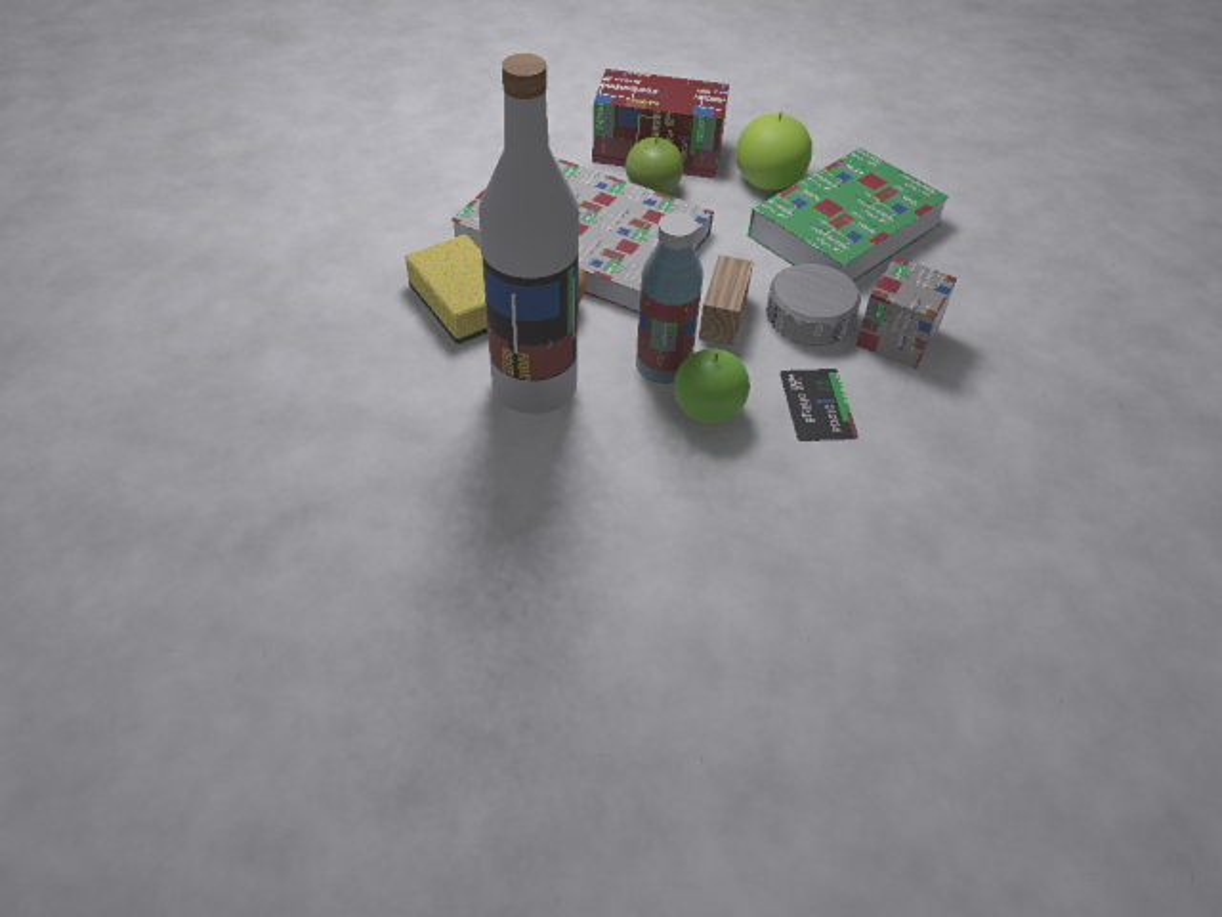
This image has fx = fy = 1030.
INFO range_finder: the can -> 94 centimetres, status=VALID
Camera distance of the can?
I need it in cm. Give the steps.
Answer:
Depth ≈ 94.0 cm (your figure)
Answer: 94.0 cm
